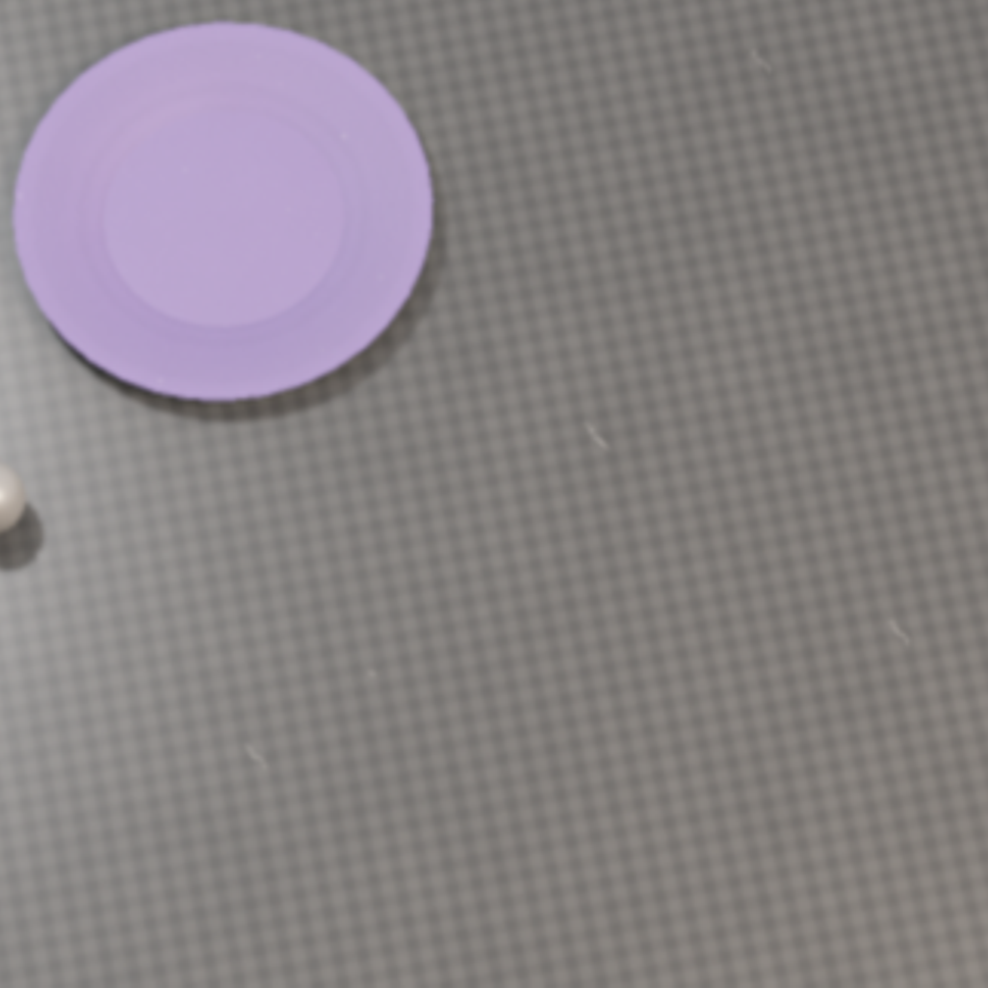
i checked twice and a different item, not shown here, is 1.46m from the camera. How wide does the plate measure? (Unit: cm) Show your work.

Distance ≈ 402.0 cm
Opposite edges: (16, 212), (429, 212)
Apparent size = 429 - 16 = 413 px
Focal length ≈ 7050 px
Real size = distance · apparent size / focal length = 402.0 · 413 / 7050 = 23.5 cm
